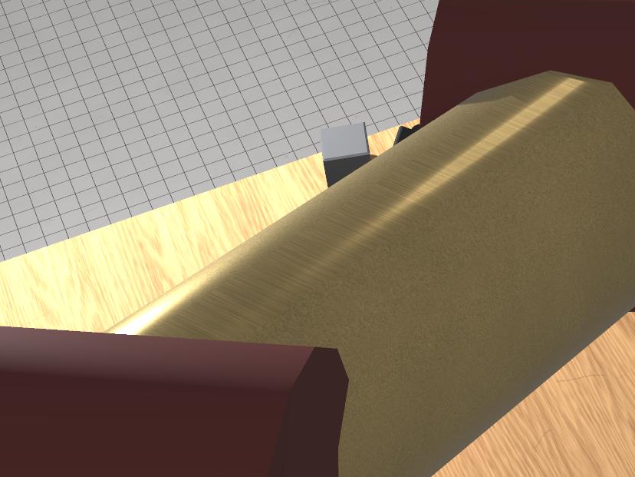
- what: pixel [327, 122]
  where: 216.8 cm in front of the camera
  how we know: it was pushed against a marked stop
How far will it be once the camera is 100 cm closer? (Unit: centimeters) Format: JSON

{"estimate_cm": 116.8}

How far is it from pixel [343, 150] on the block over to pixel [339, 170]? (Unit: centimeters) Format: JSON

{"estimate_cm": 1.2}

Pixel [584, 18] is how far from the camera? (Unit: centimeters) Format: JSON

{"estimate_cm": 65.4}

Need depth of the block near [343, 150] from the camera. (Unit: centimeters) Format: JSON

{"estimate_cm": 117}

